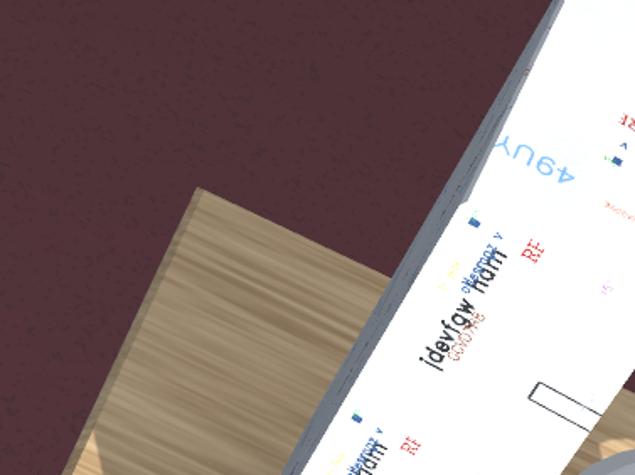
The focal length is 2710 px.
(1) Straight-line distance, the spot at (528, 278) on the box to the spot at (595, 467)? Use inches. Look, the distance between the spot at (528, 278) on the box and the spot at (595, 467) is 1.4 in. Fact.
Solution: 1.4 in
